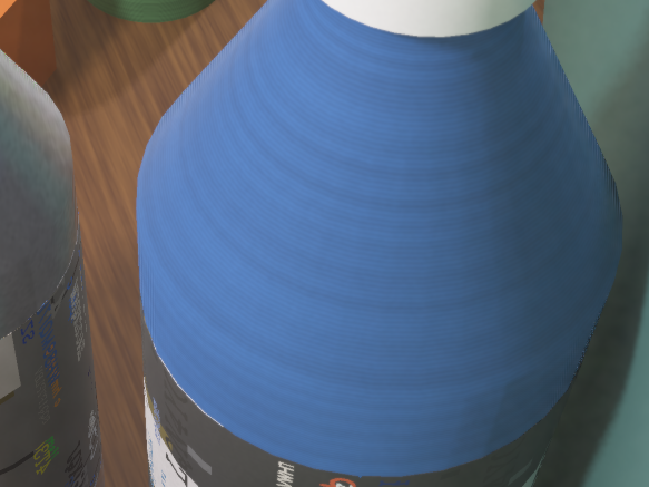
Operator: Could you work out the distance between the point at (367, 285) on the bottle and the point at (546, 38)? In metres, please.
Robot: Around 0.037 m
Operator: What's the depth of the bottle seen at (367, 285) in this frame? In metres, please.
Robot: Around 0.17 m
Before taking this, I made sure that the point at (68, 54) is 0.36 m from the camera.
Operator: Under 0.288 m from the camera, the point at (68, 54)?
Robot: No
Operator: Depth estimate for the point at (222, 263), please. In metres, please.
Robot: Around 0.162 m
